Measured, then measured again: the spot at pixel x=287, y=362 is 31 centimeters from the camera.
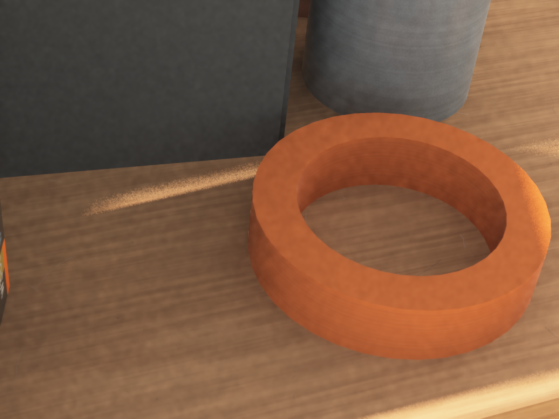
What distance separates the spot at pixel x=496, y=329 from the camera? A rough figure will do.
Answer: 32 centimeters
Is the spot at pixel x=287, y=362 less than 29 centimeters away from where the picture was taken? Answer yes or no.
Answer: No
